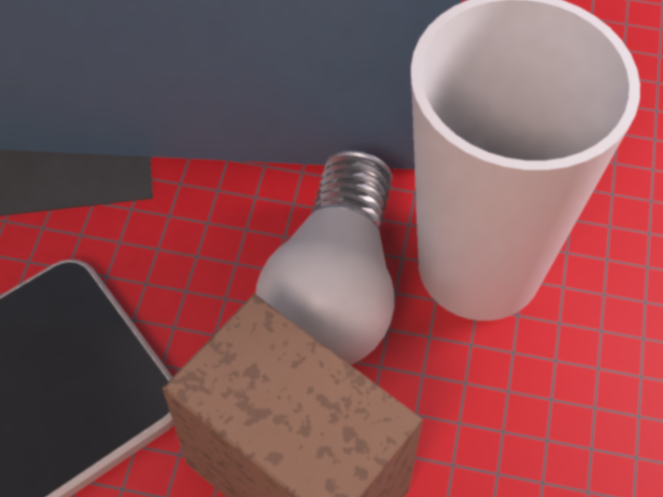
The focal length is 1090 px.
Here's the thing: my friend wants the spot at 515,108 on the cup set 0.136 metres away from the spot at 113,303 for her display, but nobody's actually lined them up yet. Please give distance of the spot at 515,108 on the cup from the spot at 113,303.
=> 0.157 metres
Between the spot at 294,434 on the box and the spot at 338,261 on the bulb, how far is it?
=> 0.07 metres
